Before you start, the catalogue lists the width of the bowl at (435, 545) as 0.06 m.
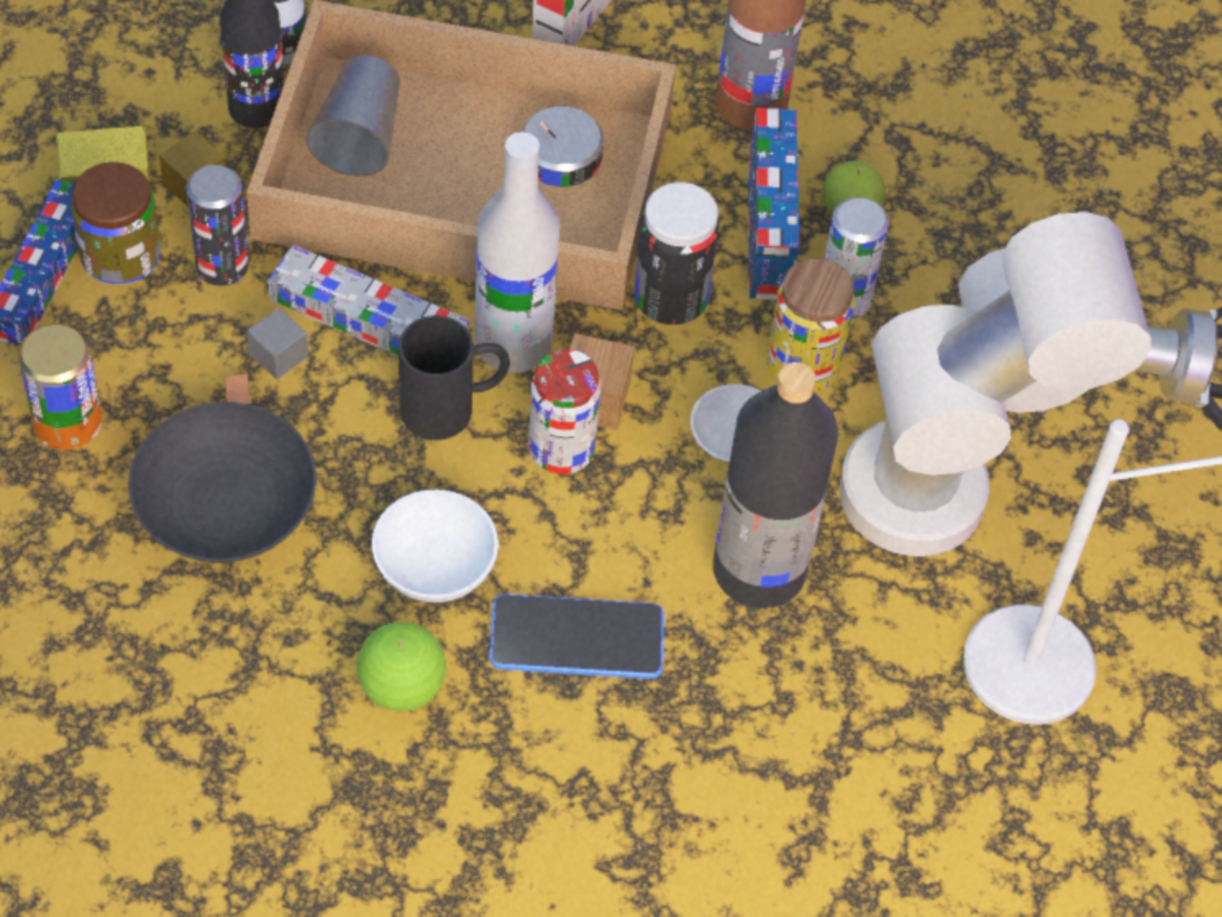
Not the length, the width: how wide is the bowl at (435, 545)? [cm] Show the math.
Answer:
Physical size ≈ 6.0 cm (given)
Answer: 6.0 cm
